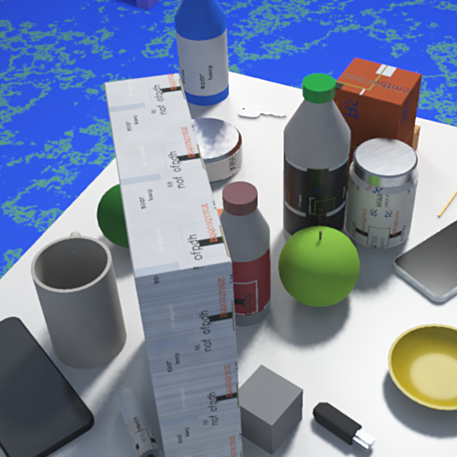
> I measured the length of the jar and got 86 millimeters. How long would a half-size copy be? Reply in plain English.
That comes to 43 millimeters.
